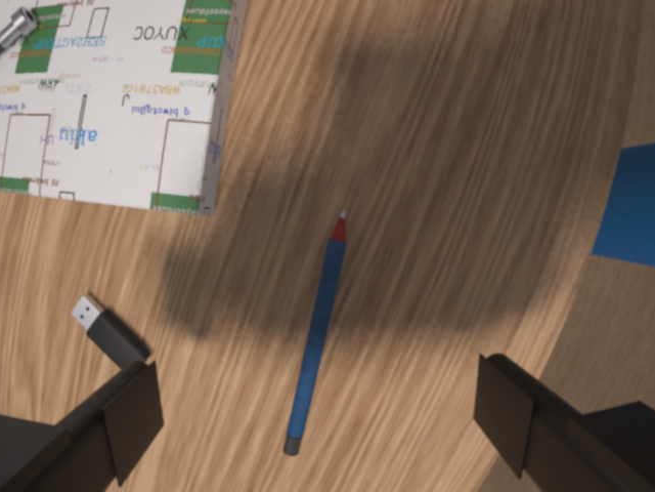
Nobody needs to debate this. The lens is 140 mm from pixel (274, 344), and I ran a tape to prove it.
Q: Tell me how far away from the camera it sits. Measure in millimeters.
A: 140 mm
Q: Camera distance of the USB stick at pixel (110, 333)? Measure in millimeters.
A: Around 130 mm
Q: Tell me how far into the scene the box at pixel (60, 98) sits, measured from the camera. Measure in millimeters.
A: Around 111 mm
